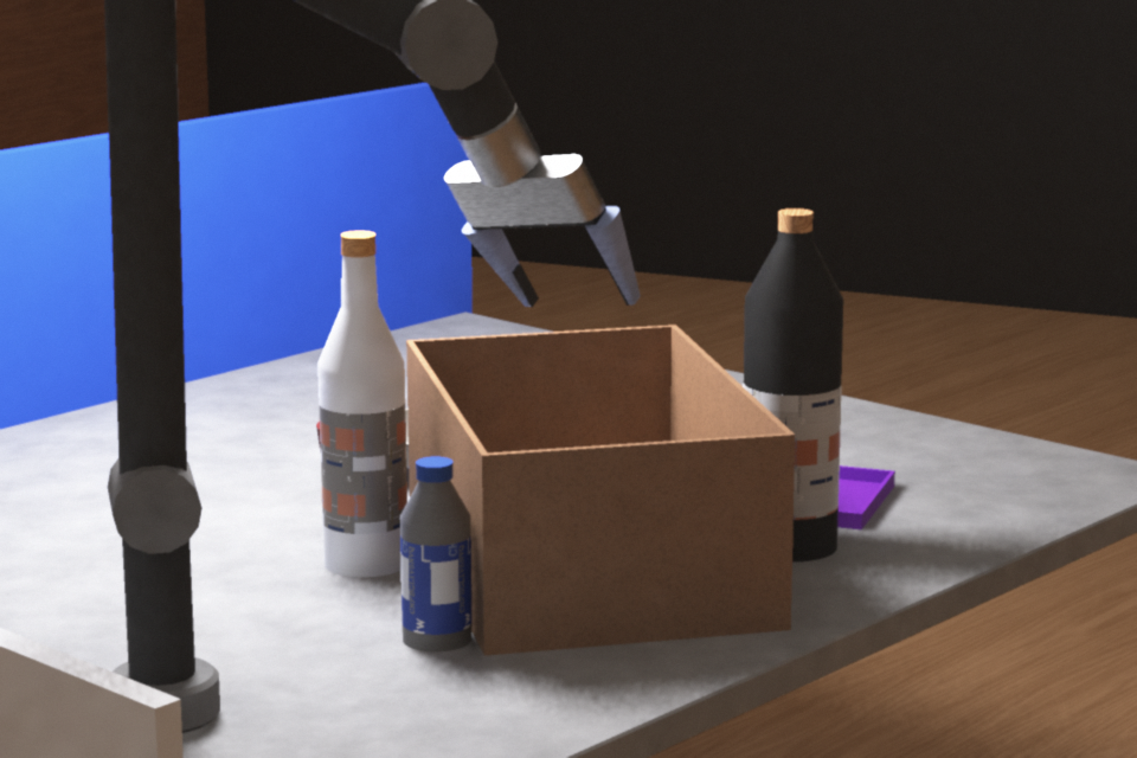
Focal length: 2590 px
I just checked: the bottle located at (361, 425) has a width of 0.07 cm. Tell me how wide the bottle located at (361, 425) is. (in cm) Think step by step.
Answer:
0.07 cm can't be right, so I'll go by the picture.
Depth ≈ 226.7 cm
Edges: (318, 405), (404, 402)
Span in the image = √((404 - 318)² + (405 - 402)²) = 86 px
Actual span = depth · span in the image / focal length = 226.7 · 86 / 2590 = 7.5 cm
